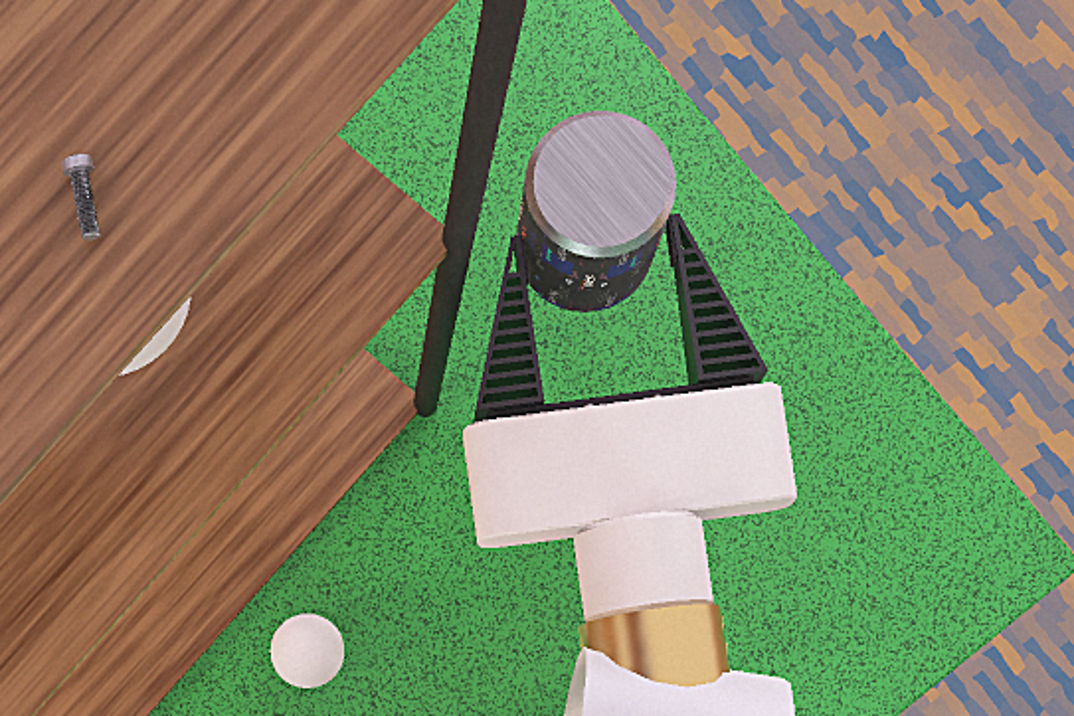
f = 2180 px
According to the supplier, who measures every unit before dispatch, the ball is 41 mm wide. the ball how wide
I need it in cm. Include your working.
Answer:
Actual size = 4.1 cm (your figure)
Answer: 4.1 cm
